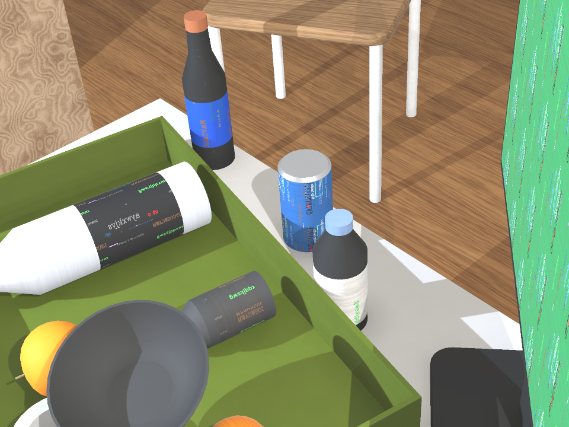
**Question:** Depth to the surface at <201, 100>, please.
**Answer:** ~1221 millimeters

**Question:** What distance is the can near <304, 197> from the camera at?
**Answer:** ~1086 millimeters

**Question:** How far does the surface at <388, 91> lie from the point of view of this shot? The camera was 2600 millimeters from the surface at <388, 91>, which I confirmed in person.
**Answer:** 2600 millimeters

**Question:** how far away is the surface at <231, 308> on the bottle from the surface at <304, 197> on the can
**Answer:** ~173 millimeters

